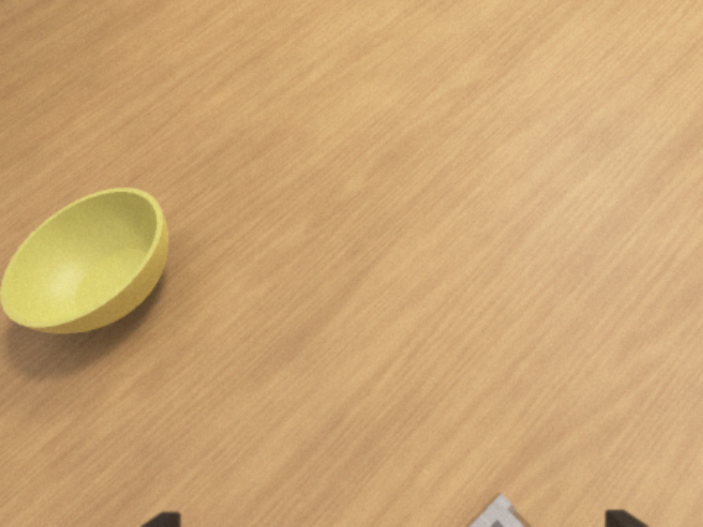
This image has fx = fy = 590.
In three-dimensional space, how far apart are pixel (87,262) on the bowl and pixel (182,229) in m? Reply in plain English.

The distance from pixel (87,262) on the bowl to pixel (182,229) is 0.055 m.

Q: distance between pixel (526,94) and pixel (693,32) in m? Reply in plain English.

A straight line from pixel (526,94) to pixel (693,32) would be 0.098 m long.

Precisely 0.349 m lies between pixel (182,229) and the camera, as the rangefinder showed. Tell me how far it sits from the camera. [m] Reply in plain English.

Measured from the camera, pixel (182,229) is 0.349 m away.

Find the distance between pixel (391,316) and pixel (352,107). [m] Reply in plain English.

Between pixel (391,316) and pixel (352,107), the distance is 0.161 m.

